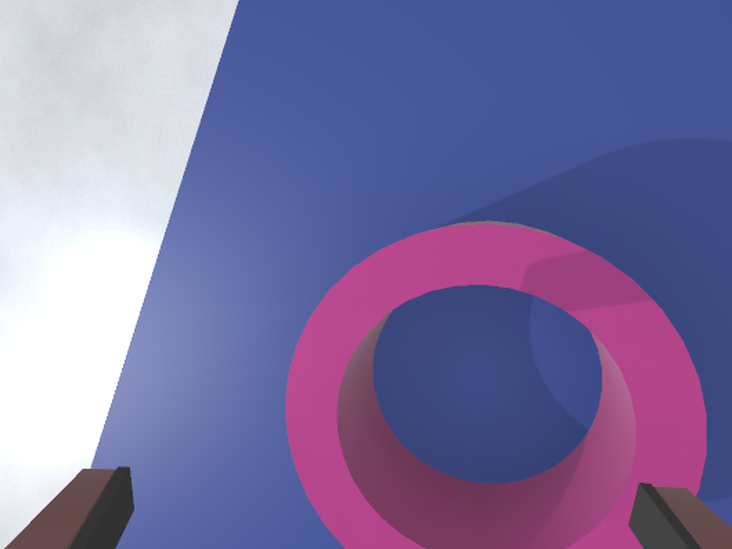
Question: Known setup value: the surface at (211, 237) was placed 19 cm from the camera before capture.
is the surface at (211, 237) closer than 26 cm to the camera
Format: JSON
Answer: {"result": true}

